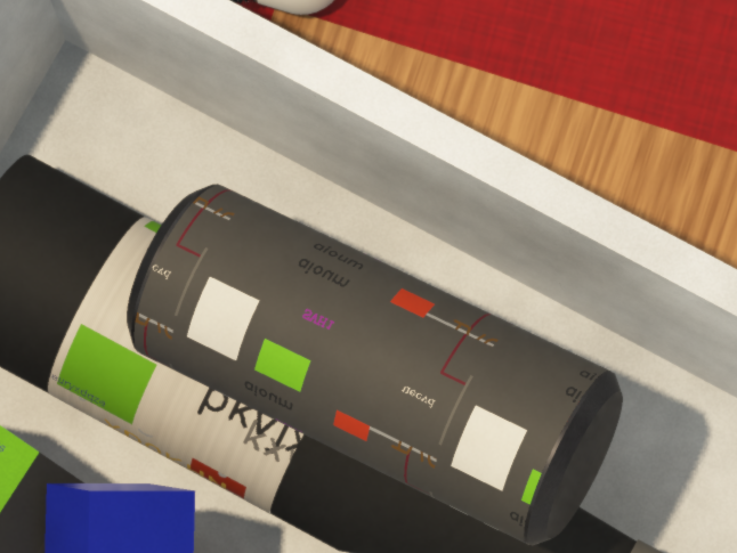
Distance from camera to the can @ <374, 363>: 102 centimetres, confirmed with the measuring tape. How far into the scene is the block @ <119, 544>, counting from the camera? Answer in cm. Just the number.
102

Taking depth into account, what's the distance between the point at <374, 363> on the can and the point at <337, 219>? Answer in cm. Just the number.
14

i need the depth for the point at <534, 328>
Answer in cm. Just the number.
114

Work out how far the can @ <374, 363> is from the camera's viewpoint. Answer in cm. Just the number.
102

